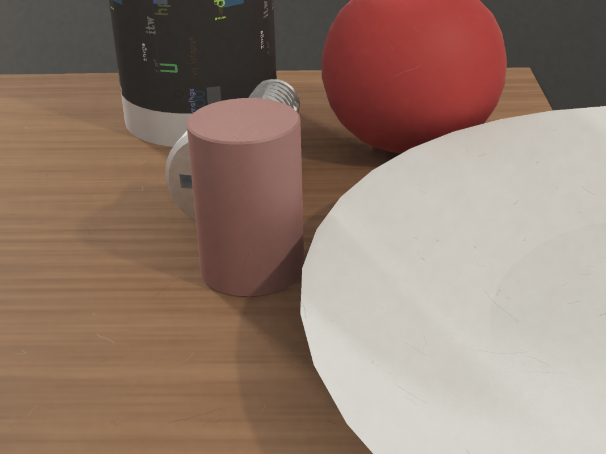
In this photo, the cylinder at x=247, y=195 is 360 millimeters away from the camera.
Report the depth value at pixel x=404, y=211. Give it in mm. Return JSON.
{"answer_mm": 398}
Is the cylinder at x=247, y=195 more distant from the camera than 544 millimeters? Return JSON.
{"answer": false}
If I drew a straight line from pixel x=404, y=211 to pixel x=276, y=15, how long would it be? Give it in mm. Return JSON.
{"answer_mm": 372}
